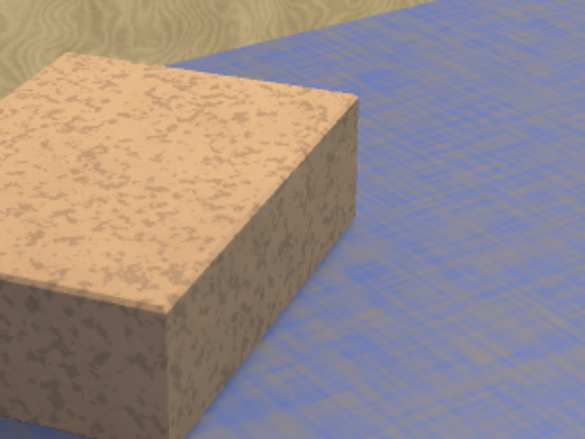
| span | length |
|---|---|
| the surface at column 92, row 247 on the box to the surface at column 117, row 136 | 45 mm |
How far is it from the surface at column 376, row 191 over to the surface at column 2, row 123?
85 mm.
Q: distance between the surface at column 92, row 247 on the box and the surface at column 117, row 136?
45 mm.
